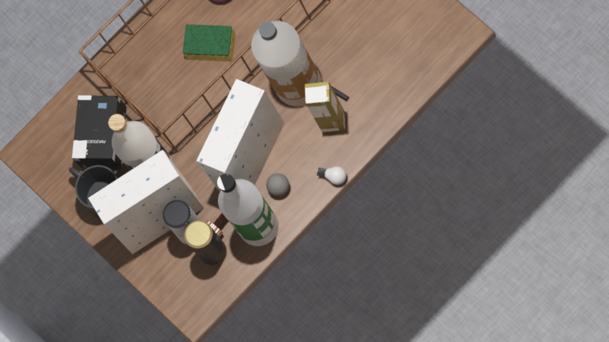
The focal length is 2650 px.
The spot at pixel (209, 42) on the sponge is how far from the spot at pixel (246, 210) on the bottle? 1.4 ft.
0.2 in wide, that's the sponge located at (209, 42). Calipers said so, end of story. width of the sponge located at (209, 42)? I think there's been a mix-up: it looks like 0.2 ft, not 0.2 in.
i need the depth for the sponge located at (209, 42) 16.4 ft.
